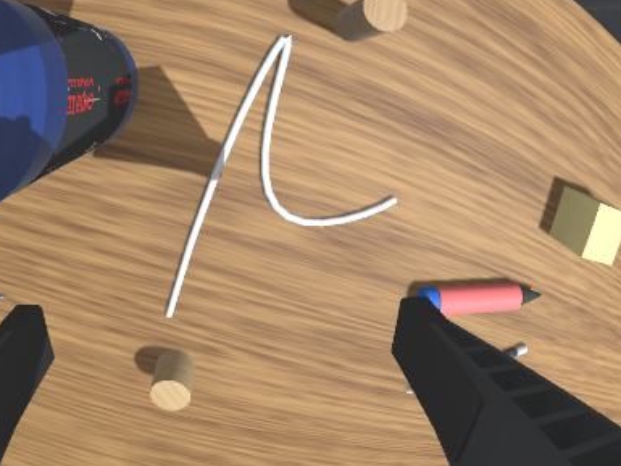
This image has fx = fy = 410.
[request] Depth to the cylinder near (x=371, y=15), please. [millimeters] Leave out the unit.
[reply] 143
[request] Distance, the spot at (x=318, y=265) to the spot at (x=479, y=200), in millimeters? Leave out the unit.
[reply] 104
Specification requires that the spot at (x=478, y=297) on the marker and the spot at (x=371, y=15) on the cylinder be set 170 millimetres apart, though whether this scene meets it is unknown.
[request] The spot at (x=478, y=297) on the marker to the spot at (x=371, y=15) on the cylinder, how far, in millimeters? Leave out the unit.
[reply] 172
